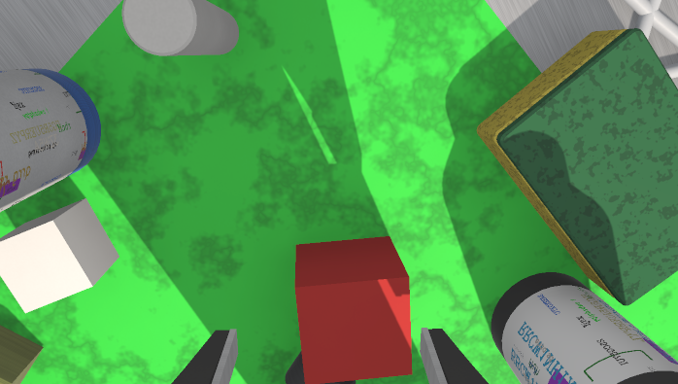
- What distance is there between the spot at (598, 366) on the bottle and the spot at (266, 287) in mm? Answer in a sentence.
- I'd say 146 millimetres.
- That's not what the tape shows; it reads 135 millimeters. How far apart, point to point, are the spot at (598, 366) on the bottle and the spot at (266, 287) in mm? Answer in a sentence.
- I get 135 millimetres.
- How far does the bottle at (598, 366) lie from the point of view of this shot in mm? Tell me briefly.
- 170 millimetres.
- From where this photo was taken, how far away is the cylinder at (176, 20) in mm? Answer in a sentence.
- The camera is 114 millimetres from the cylinder at (176, 20).
